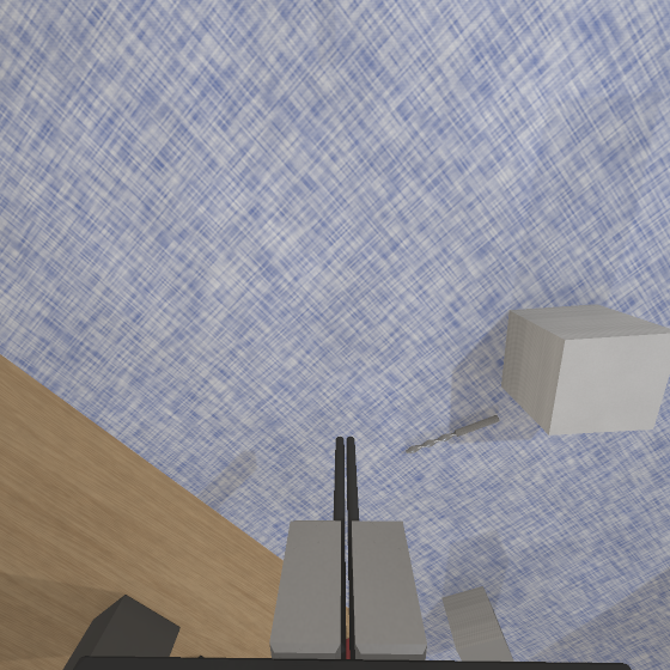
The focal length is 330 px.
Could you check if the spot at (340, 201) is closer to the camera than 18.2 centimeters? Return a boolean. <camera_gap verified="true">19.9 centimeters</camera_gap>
False
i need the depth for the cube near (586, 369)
17.2 centimeters.
